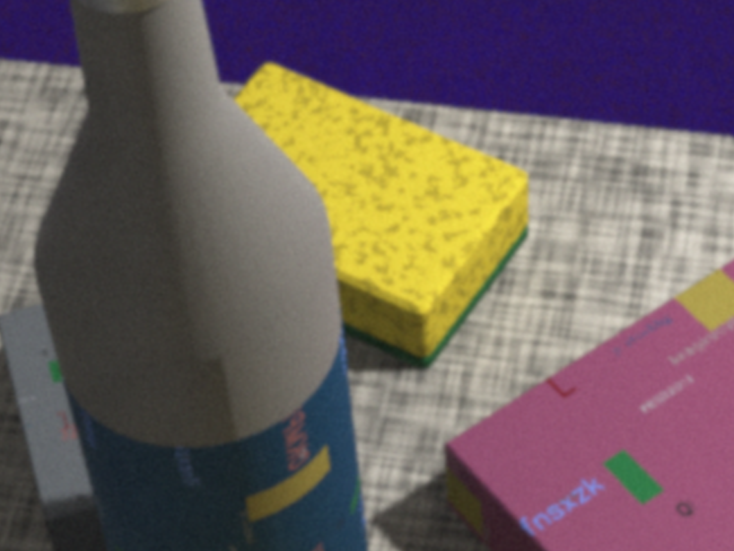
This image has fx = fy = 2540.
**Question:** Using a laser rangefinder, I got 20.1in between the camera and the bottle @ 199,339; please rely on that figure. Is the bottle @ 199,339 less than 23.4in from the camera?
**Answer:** yep

